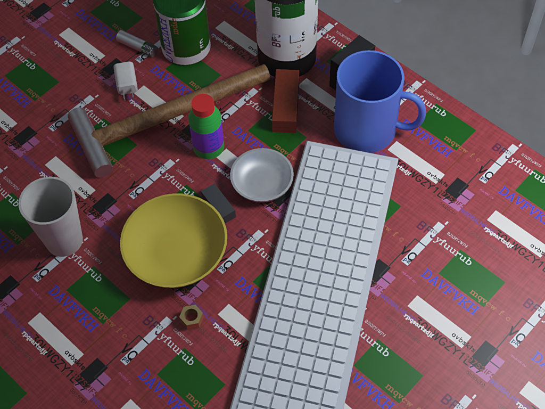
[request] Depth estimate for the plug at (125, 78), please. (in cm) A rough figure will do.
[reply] 133 cm
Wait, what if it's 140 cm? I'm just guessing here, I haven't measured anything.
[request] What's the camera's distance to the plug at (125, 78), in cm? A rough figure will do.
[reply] 133 cm
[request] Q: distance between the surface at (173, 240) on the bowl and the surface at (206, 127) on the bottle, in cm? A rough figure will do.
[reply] 16 cm
